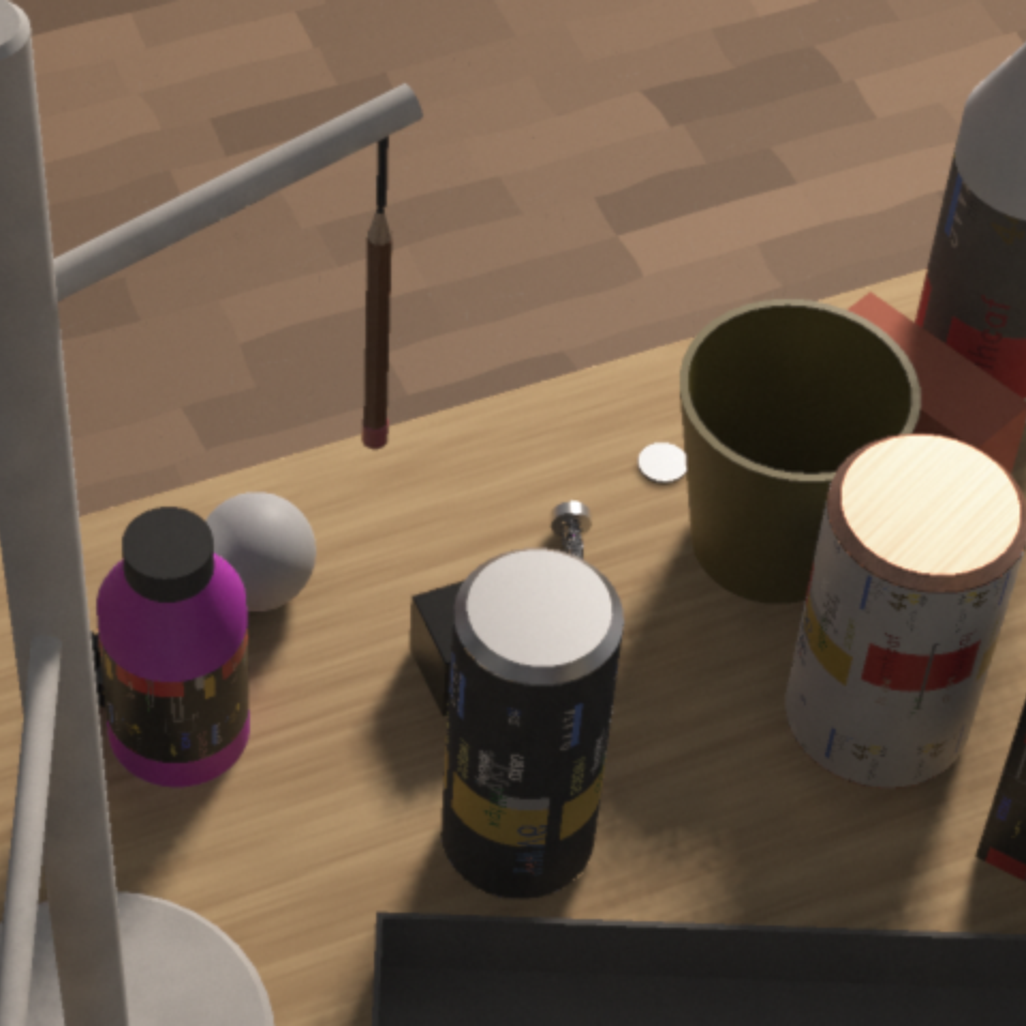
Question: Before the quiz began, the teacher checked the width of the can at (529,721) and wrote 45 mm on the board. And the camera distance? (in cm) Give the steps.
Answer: Physical size = 4.5 cm (as stated)
Opposite edges: (448, 718), (608, 729)
Size in pixels = sqrt((608 - 448)^2 + (729 - 718)^2) = 160 px
Focal length ≈ 3000 px
Depth = focal length * physical size / size in pixels = 3000 * 4.5 / 160 = 84.4 cm
